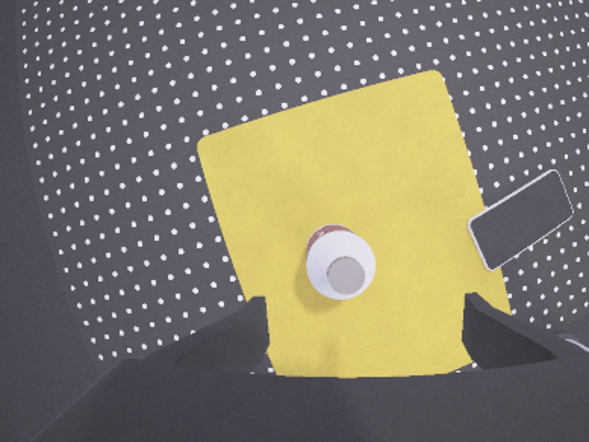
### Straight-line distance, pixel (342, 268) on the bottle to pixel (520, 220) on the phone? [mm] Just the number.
289

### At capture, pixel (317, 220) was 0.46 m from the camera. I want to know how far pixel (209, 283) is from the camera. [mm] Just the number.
470

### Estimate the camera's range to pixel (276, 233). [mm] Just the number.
462

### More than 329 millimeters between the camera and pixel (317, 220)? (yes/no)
Yes.

